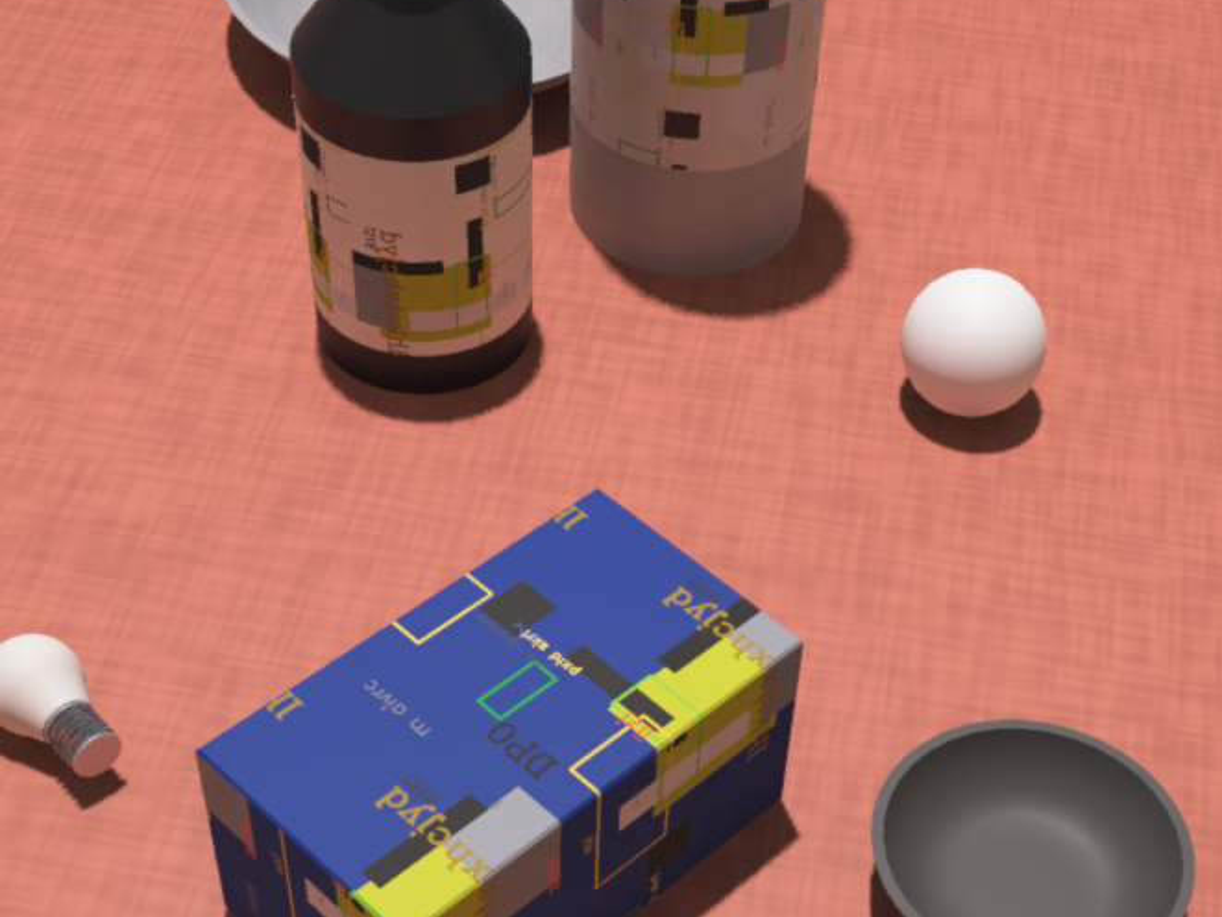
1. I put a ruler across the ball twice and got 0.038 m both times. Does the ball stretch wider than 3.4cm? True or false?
True
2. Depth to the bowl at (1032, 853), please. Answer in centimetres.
49.6
